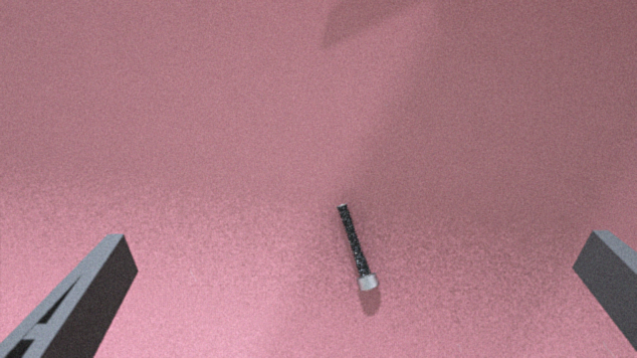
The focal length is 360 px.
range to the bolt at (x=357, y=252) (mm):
157
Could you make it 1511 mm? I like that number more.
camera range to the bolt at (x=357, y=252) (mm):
157
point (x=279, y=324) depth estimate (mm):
166
